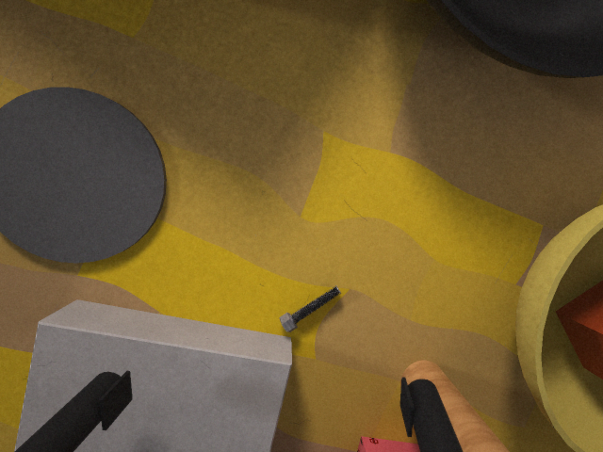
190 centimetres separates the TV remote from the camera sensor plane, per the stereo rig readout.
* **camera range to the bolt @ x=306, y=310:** 20.9 centimetres
